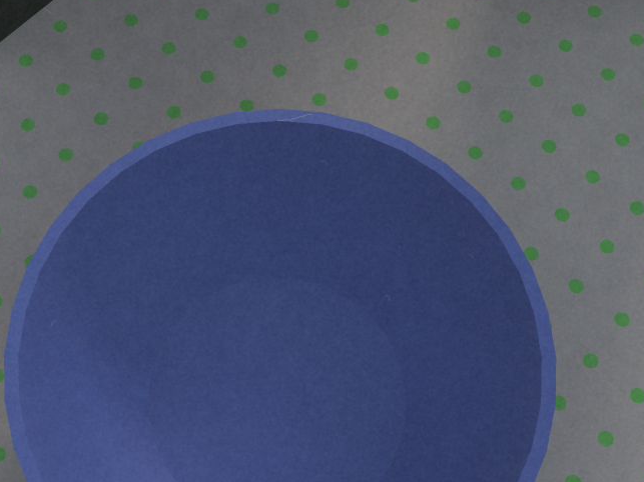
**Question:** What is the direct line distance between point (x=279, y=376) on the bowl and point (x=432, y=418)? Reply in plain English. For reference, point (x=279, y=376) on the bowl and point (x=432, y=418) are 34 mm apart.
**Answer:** Straight line: 34 mm.

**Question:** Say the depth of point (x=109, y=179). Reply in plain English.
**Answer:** The depth is 257 mm.

